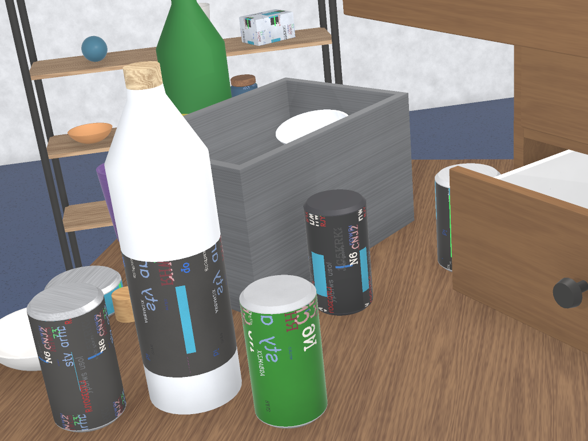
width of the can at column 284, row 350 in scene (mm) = 64
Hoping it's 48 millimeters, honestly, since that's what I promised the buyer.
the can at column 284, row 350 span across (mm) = 64
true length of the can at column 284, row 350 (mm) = 133
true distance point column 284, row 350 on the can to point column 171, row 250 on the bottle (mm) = 127
